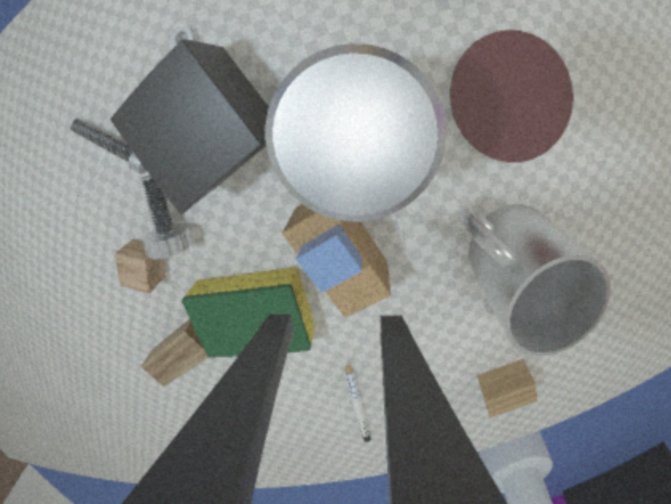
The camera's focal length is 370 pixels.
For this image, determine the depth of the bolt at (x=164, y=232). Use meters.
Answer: Maybe 0.258 metres.
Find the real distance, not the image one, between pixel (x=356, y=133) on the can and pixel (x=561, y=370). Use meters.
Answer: roughly 0.343 metres
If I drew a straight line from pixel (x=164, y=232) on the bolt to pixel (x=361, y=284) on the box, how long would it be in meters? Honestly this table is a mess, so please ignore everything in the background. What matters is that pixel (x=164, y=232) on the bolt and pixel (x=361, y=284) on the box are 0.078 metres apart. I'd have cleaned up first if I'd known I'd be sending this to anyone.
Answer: 0.078 metres
